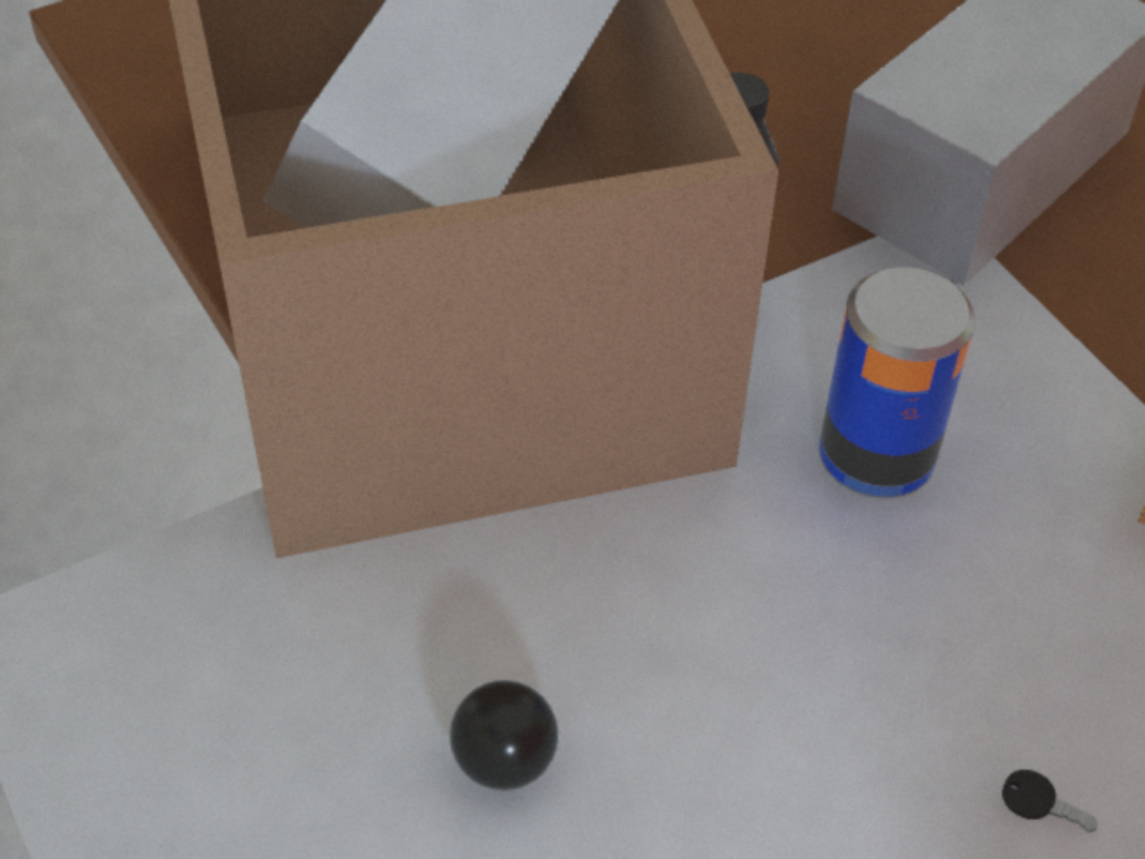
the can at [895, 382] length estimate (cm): 13.1
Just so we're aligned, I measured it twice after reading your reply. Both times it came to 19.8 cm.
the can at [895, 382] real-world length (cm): 19.8
